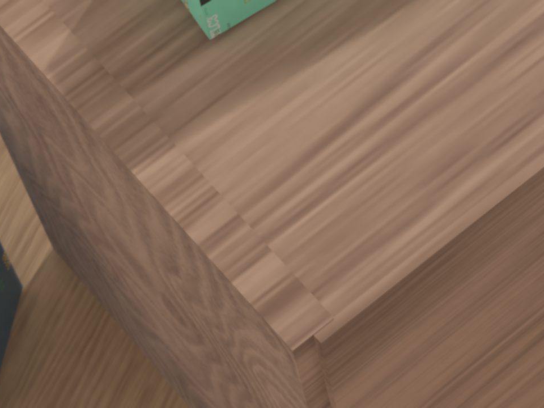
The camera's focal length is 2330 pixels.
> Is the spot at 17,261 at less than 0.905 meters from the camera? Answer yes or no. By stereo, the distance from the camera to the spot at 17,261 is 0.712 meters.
yes
